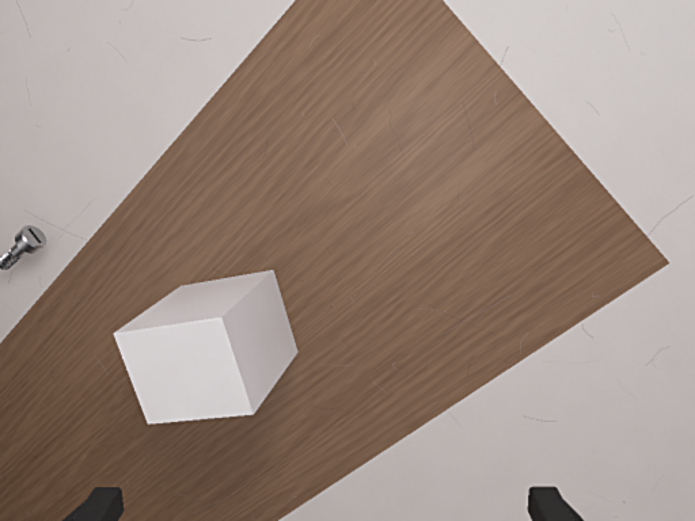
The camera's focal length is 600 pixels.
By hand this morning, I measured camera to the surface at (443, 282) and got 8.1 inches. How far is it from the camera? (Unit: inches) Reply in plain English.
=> It's 8.1 inches away.
